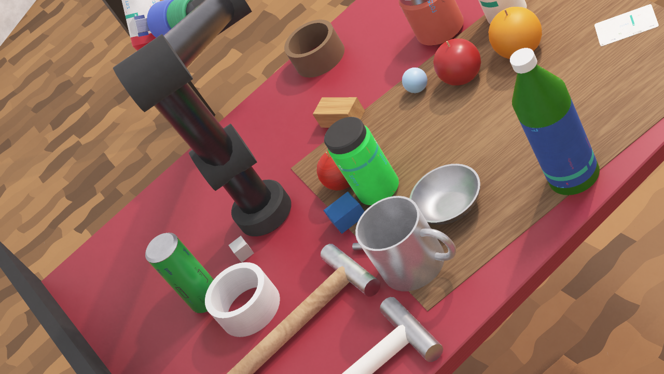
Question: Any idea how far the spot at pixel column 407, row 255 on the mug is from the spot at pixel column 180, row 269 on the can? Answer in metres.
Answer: 0.34 m.

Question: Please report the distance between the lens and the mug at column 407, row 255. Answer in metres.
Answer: 1.38 m.

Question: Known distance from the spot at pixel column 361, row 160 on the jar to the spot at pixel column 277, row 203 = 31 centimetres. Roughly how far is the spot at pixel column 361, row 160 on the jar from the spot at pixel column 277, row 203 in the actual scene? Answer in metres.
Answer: 0.31 m.

